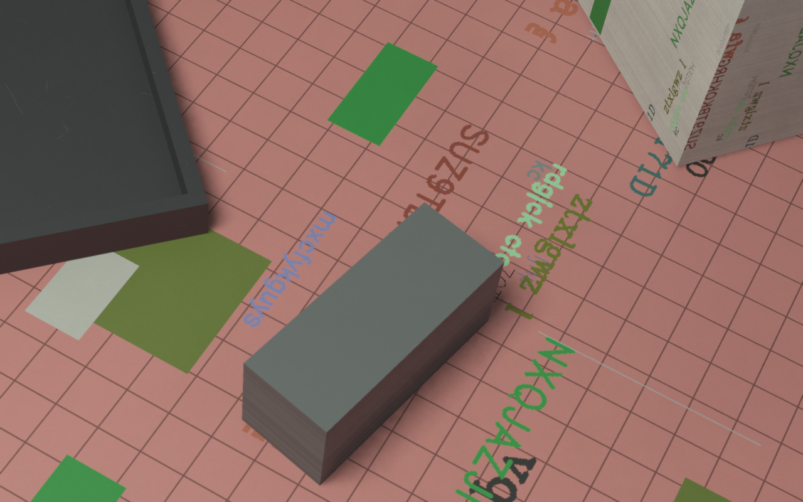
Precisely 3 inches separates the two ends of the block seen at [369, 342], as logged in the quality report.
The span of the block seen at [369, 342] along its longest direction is 3 inches.
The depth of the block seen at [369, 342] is 15 inches.
